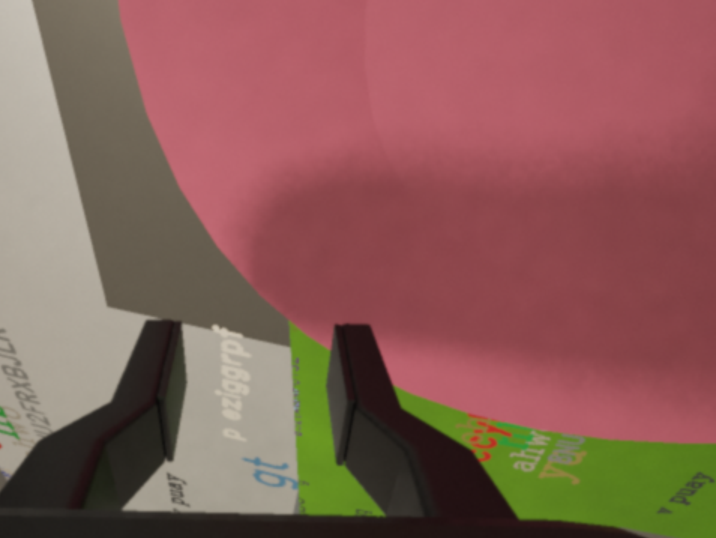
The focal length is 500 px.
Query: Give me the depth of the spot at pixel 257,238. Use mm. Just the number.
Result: 145
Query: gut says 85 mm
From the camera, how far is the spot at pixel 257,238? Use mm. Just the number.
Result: 145
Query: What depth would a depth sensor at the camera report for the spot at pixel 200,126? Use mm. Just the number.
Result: 123
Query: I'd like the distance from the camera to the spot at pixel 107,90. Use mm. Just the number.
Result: 135
